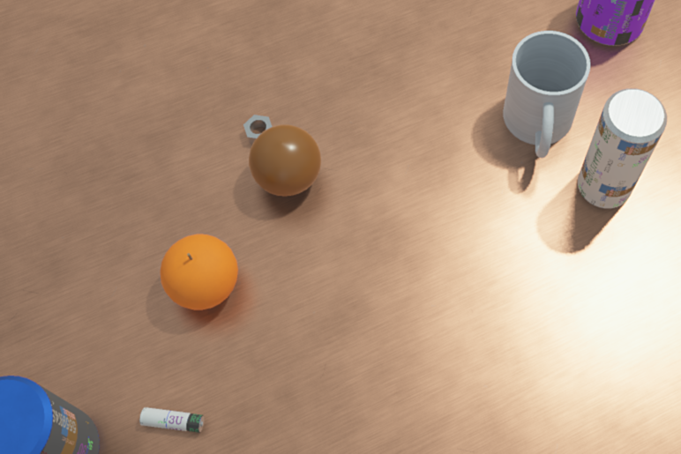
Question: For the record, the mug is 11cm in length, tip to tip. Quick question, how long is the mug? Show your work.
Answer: Actual size ≈ 11.0 cm (as stated)
So the length is 11.0 cm.
